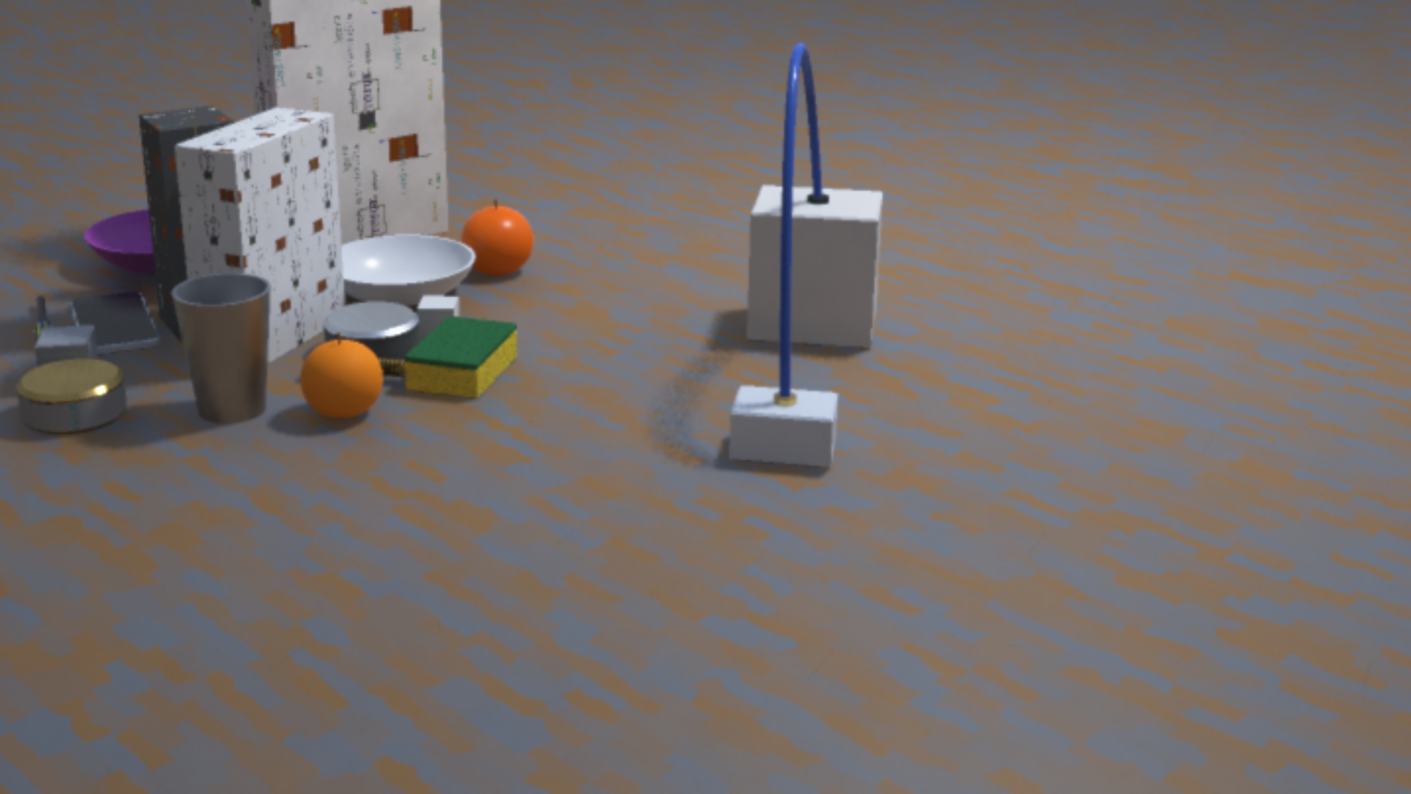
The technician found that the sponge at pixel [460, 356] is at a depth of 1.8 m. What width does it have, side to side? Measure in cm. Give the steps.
Depth = 180.0 cm (your figure)
Edge pixels: (412, 351), (509, 362)
Size in pixels = sqrt((509 - 412)^2 + (362 - 351)^2) = 98 px
Focal length: about 1690 px
Real size = depth * size in pixels / focal length = 180.0 * 98 / 1690 = 10.4 cm
